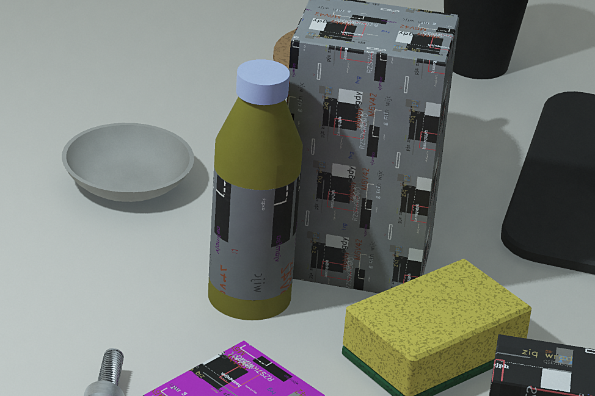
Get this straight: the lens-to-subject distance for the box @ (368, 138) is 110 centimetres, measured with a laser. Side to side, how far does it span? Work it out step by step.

Distance from the camera ≈ 110.0 cm (your figure)
Opposite edges: (301, 137), (441, 155)
Apparent size = √((441 − 301)² + (155 − 137)²) = 141 px
Focal length ≈ 1860 px
Real size = distance from the camera × apparent size ÷ focal length = 110.0 × 141 ÷ 1860 = 8.3 cm
